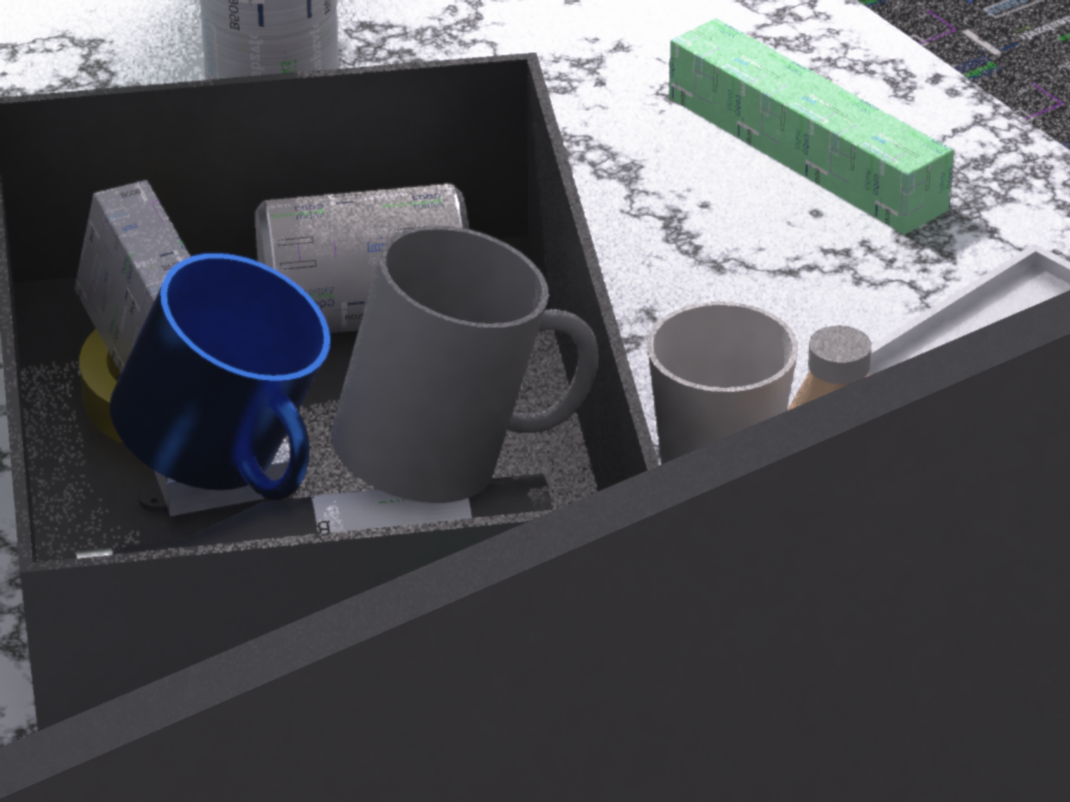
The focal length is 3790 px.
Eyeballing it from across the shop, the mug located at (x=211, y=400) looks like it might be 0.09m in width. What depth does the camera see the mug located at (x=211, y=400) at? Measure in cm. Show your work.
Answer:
Real size ≈ 9.1 cm
Endpoints: (128, 356), (308, 388)
Size in pixels = √((308 - 128)² + (388 - 356)²) = 183 px
Distance from the camera = focal length × real size / size in pixels = 3790 × 9.1 / 183 = 188.5 cm
